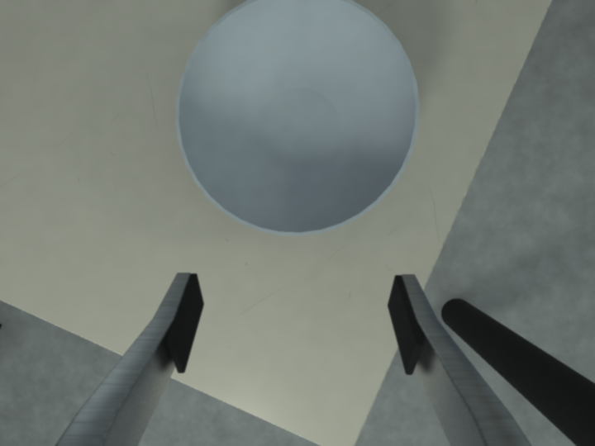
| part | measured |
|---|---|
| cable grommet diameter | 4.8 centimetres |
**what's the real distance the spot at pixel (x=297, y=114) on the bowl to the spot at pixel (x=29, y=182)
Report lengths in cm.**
28.3

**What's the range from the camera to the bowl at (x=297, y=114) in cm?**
32

